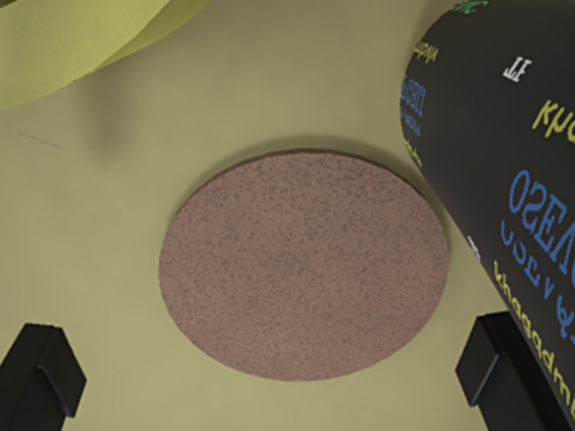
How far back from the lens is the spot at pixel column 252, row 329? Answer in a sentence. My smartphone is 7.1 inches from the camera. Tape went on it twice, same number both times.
Relative to the camera, the spot at pixel column 252, row 329 sits at a depth of 6.1 inches.
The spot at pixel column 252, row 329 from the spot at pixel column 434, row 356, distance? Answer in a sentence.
In the real scene, the spot at pixel column 252, row 329 and the spot at pixel column 434, row 356 are separated by 3.3 inches, point to point.
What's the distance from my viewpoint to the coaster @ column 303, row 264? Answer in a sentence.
The scene depth at the coaster @ column 303, row 264 is 5.5 inches.
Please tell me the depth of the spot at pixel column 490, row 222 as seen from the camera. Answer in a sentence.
Seen from the camera, the spot at pixel column 490, row 222 lies at a depth of 2.5 inches.
